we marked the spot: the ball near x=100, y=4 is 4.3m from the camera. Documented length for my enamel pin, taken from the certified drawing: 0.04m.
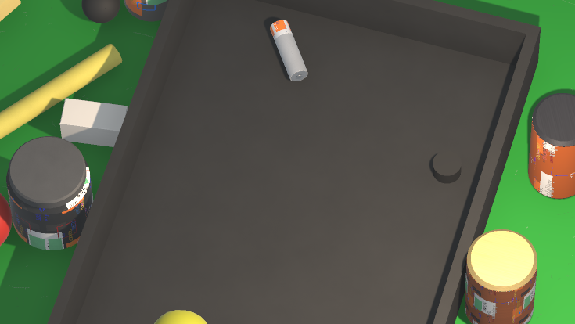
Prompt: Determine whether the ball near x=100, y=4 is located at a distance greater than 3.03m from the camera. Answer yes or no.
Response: yes

